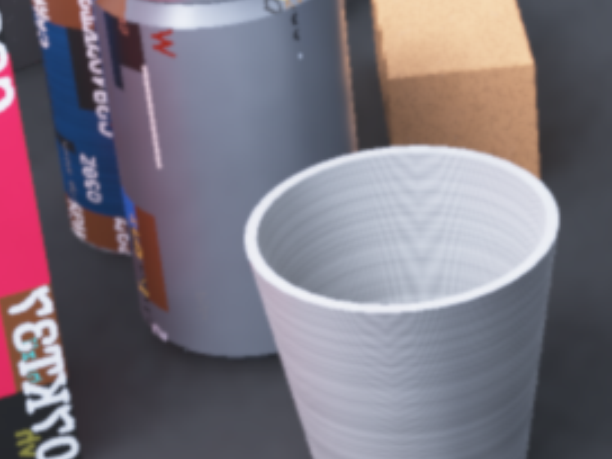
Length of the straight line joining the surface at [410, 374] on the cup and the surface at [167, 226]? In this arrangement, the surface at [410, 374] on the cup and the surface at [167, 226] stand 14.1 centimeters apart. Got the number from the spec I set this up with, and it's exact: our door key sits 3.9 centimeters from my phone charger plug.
14.1 centimeters
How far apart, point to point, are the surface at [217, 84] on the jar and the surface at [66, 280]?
15.7 centimeters
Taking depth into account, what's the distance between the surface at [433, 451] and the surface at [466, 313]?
5.6 centimeters
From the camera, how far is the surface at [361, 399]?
67.9 centimeters
